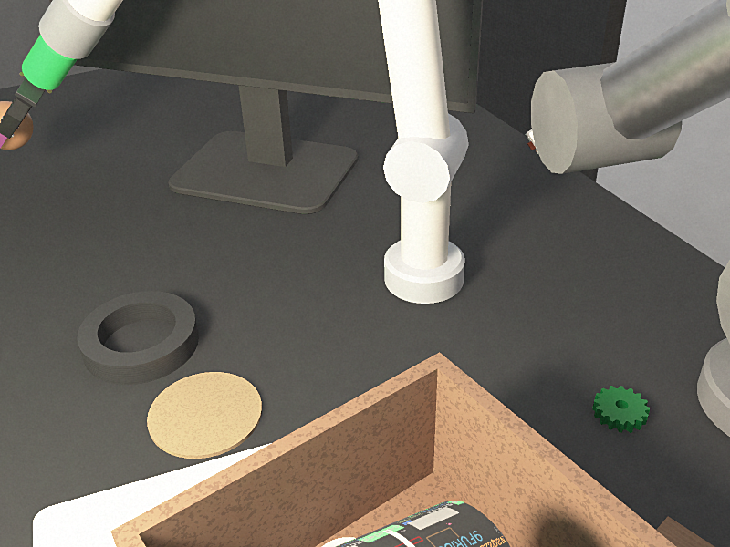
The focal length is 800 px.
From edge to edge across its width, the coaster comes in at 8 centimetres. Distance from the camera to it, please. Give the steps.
True size ≈ 8.0 cm (your figure)
Opposite edges: (150, 433), (259, 397)
Apparent size = √((259 − 150)² + (433 − 397)²) = 115 px
Distance from the camera = focal length × true size ÷ apparent size = 800 × 8.0 ÷ 115 = 55.7 cm
